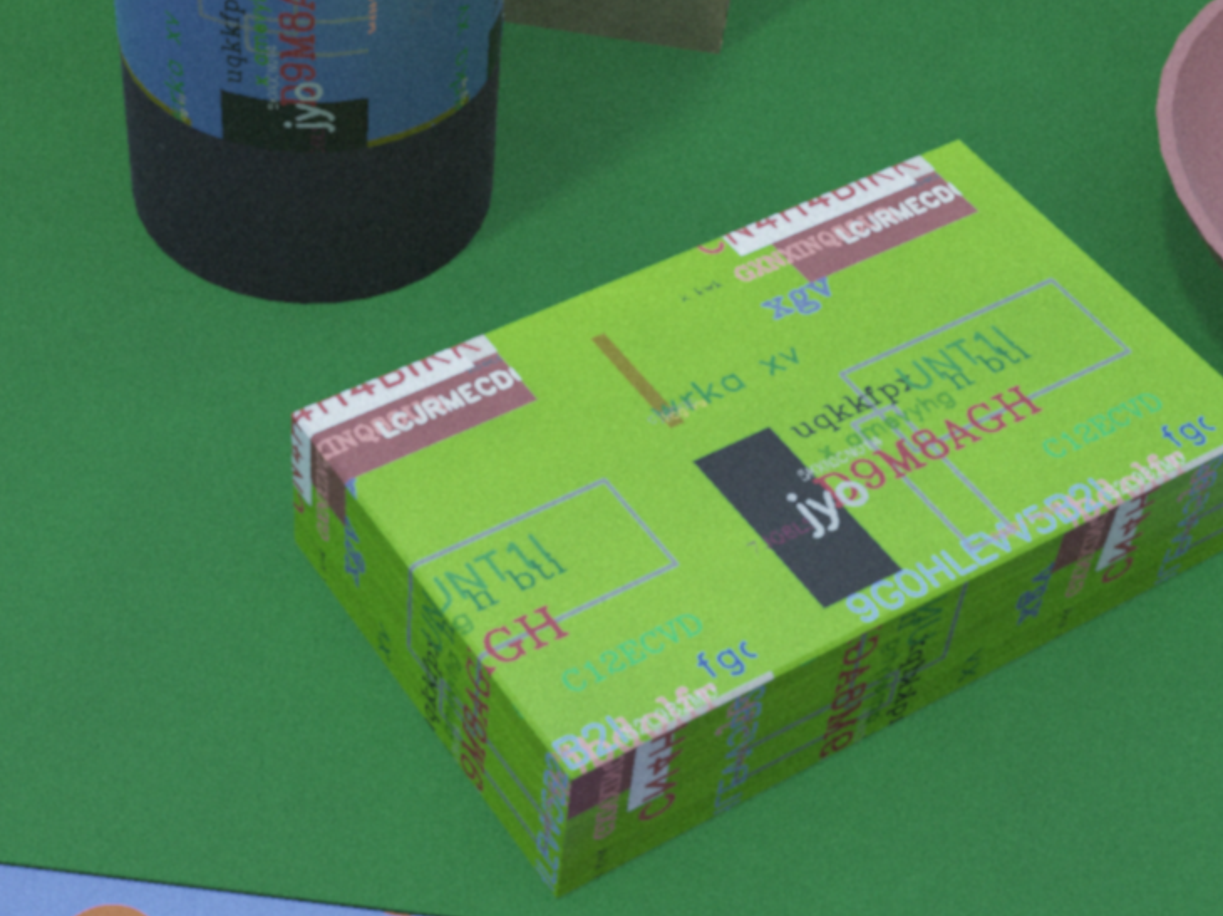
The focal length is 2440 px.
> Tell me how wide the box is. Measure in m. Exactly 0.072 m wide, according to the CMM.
0.072 m
